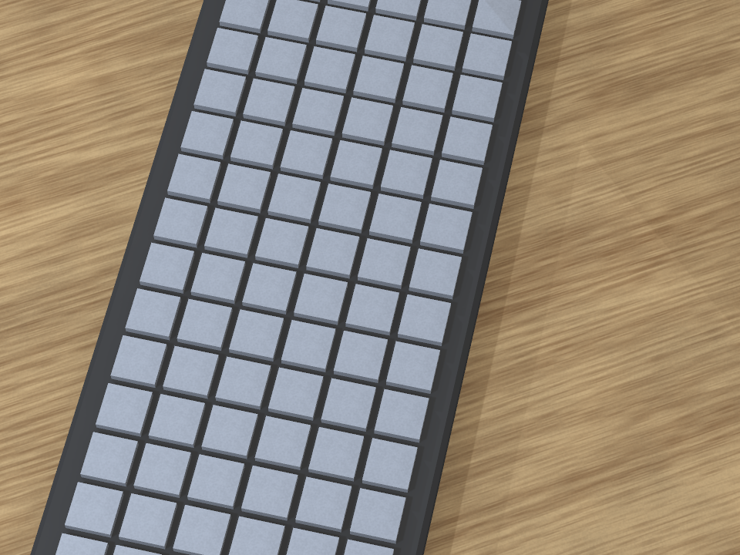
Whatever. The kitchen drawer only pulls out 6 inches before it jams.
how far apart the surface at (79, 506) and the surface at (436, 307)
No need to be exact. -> 6 inches
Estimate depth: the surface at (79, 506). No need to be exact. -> 29 inches
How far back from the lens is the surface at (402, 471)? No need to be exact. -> 29 inches
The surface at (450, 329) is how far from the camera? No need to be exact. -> 30 inches
